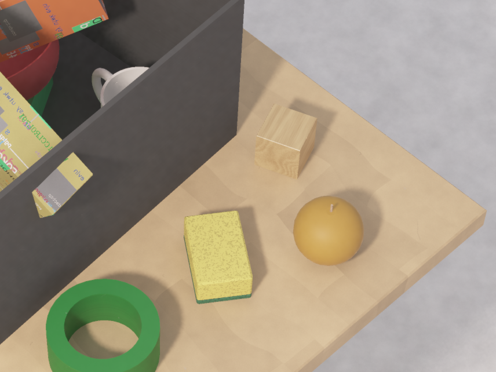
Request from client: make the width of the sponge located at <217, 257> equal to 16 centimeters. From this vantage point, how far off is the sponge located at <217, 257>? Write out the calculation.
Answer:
Real span: about 6.0 cm
Edge pixels: (189, 262), (246, 251)
Apparent span = sqrt((246 - 189)^2 + (262 - 251)^2) = 58 px
Focal length: about 1740 px
Depth = focal length * real span / apparent span = 1740 * 6.0 / 58 = 180.0 cm
